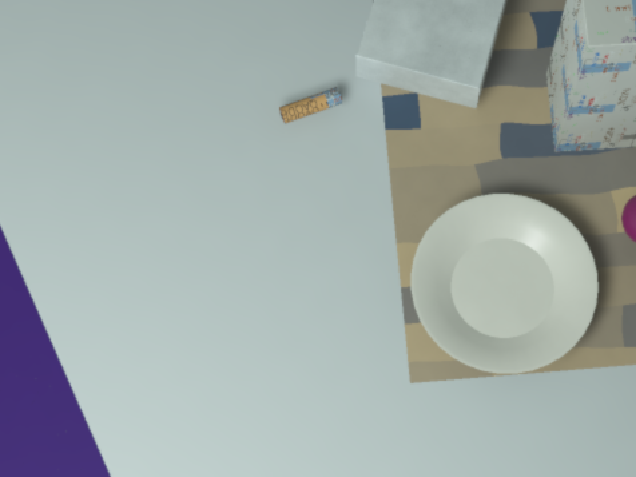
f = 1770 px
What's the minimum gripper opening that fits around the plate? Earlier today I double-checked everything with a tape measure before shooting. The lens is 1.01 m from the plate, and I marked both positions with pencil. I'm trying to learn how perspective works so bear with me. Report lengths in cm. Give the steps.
Distance = 101.0 cm (your figure)
Edges: (438, 218), (570, 349)
Size in the image = √((570 − 438)² + (349 − 218)²) = 186 px
Physical size = distance × size in the image / focal length = 101.0 × 186 / 1770 = 10.6 cm
